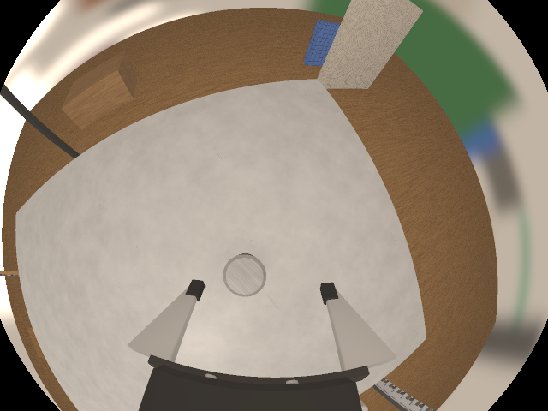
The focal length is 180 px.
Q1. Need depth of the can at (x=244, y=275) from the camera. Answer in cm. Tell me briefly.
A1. The camera sees the can at (x=244, y=275) at a depth of 20.6 centimetres.

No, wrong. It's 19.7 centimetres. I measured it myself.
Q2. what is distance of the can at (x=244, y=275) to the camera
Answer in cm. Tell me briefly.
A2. The can at (x=244, y=275) is at a depth of 19.7 centimetres.

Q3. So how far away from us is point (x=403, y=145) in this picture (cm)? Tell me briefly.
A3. The camera sees point (x=403, y=145) at a depth of 161.5 centimetres.

